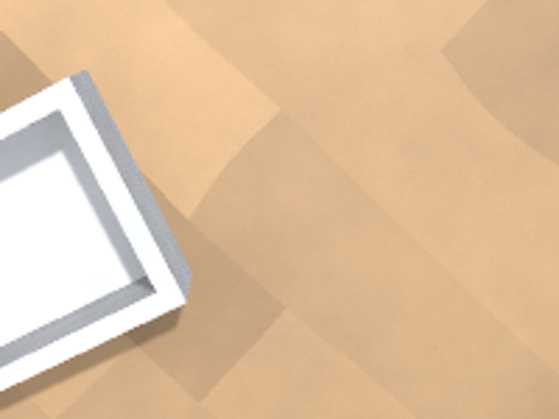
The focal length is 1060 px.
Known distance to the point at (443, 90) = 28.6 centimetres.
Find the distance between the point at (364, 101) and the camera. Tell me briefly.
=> The depth of the point at (364, 101) is 28.6 centimetres.
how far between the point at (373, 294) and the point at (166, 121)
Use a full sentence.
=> A straight line from the point at (373, 294) to the point at (166, 121) would be 7.4 centimetres long.
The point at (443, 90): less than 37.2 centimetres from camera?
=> Yes
